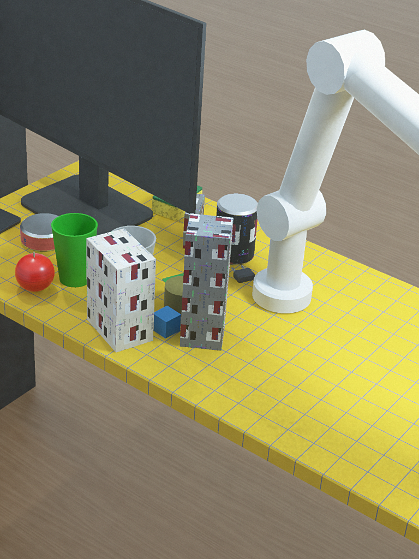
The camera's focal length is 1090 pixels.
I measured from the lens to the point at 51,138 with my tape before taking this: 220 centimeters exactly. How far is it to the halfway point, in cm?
110 centimeters
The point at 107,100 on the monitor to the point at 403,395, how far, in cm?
about 77 centimeters
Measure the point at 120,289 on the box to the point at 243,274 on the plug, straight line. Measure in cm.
about 33 centimeters
